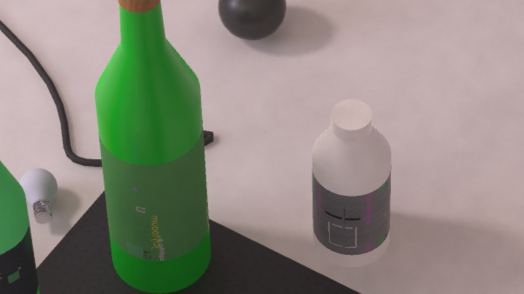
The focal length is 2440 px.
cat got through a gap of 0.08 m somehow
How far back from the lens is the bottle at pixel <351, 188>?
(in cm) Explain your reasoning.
Real size ≈ 5.7 cm
Edges: (312, 183), (390, 183)
Size in pixels = 390 − 312 = 78 px
Depth = focal length × real size ÷ size in pixels = 2440 × 5.7 ÷ 78 = 178.3 cm
